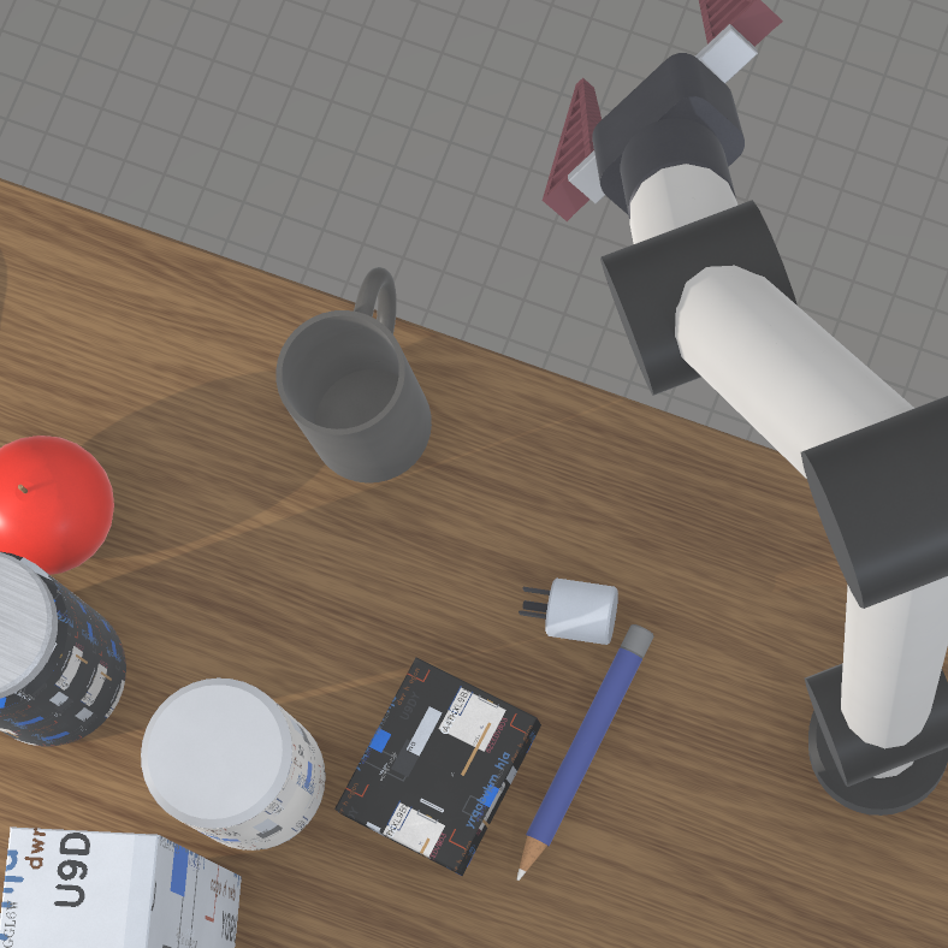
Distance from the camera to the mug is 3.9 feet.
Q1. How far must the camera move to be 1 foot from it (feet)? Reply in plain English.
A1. Going by the figure you gave, it's 2.9 feet.

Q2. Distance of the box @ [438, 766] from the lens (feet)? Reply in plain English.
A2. 3.7 feet from the camera.

